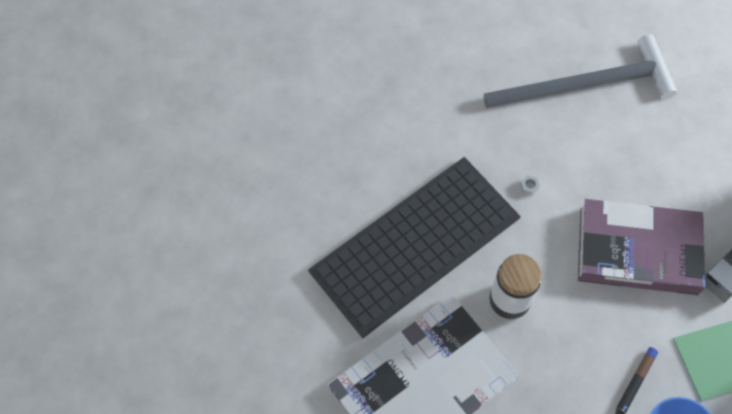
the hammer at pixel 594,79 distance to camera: 1.439 m
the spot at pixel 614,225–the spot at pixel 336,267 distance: 0.413 m
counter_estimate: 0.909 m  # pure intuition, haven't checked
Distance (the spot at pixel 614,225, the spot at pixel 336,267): 0.413 m
